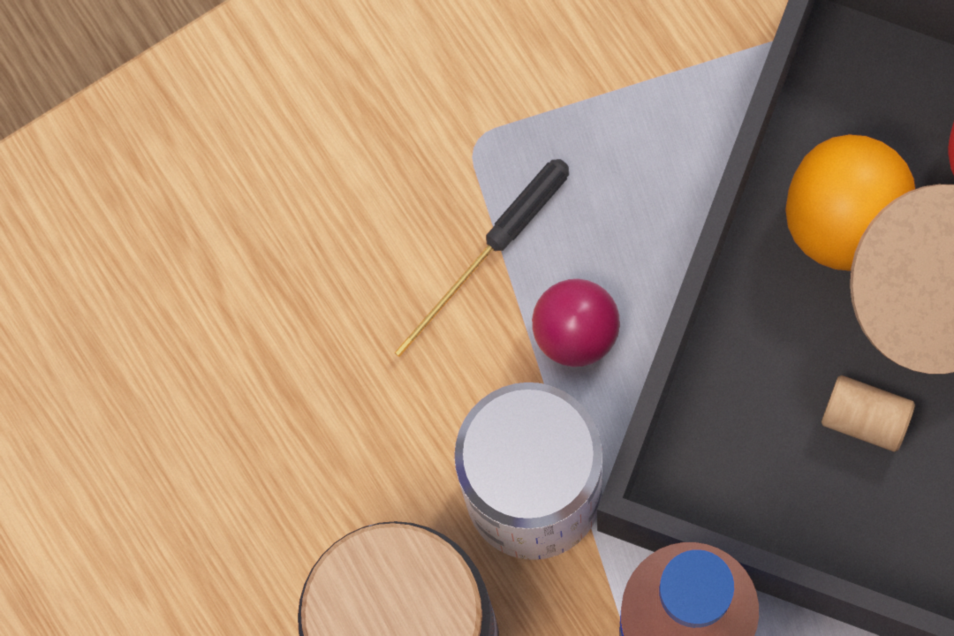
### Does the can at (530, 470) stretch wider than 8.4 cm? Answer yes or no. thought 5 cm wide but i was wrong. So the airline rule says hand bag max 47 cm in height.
no

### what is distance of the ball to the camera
approximately 140.5 cm

